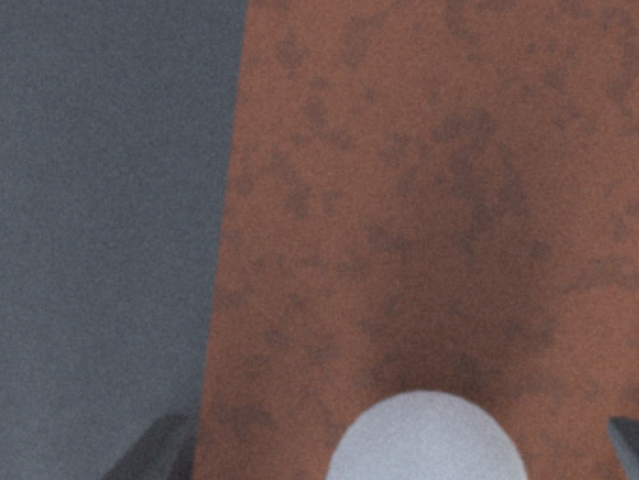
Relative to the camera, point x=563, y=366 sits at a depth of 6 in.
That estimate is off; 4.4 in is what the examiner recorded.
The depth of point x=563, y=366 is 4.4 in.
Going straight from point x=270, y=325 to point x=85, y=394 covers 1.4 in.
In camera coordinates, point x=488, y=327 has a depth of 4.4 in.
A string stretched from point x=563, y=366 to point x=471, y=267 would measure 0.9 in.
